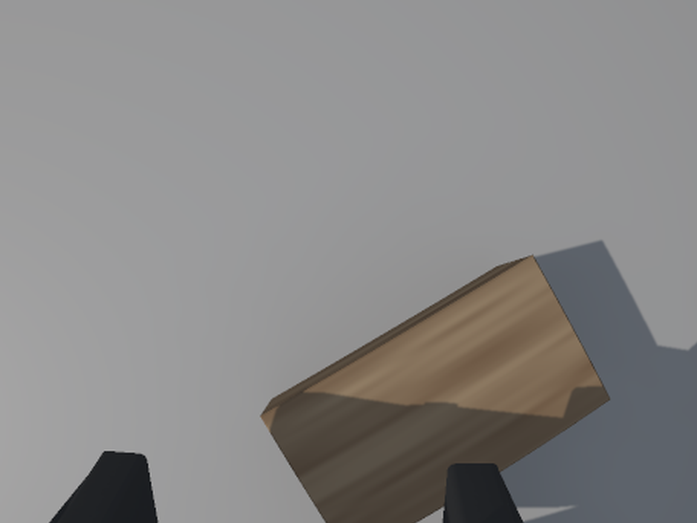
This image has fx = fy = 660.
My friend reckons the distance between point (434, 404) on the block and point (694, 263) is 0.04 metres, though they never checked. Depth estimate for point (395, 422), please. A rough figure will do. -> About 0.12 metres
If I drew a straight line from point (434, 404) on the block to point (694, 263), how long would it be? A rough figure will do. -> About 0.08 metres
